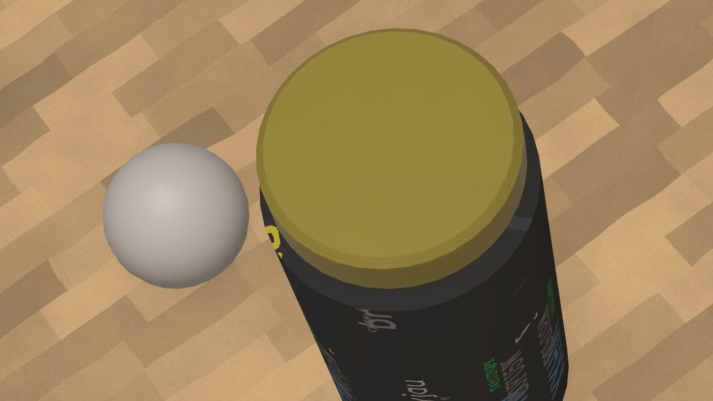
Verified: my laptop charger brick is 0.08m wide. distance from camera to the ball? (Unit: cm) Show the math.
Physical size ≈ 4.2 cm
Edges: (114, 254), (237, 176)
Size in the image = √((237 - 114)² + (254 - 176)²) = 146 px
Focal length ≈ 2030 px
Depth = focal length · physical size / size in the image = 2030 · 4.2 / 146 = 58.4 cm
